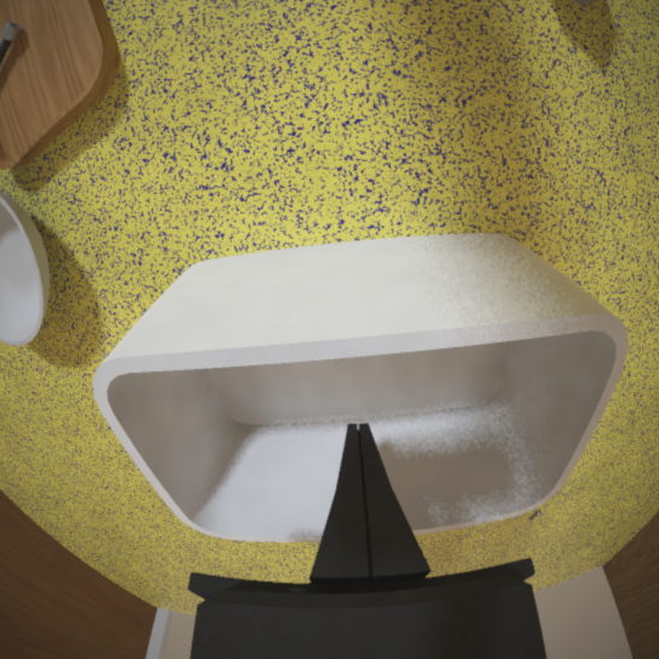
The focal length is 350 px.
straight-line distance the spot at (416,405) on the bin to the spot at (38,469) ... 42 centimeters
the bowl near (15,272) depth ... 16 centimeters
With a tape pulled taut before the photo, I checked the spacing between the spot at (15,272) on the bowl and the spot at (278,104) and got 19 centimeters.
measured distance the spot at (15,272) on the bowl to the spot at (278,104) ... 19 centimeters
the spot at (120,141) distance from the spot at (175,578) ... 60 centimeters
